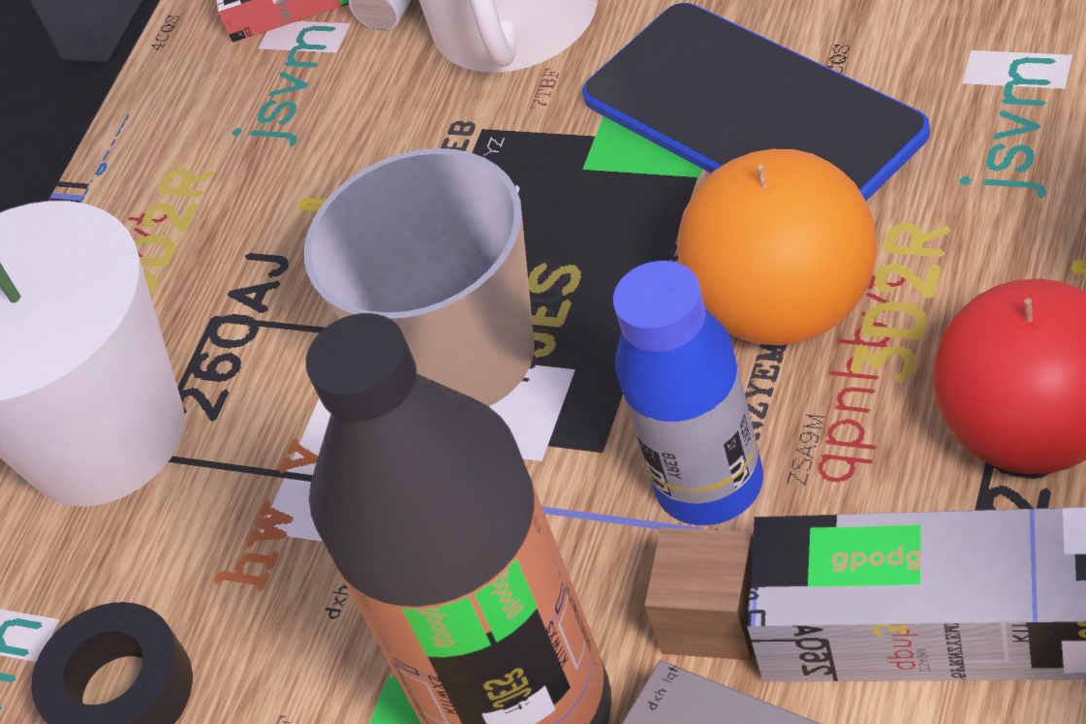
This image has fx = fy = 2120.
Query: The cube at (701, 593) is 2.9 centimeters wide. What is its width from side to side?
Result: 2.9 centimeters
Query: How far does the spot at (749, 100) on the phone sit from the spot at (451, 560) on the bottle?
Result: It comes to 29.2 centimeters.
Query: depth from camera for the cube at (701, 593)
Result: The camera is 61.4 centimeters from the cube at (701, 593).
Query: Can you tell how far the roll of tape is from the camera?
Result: 65.3 centimeters from the camera.
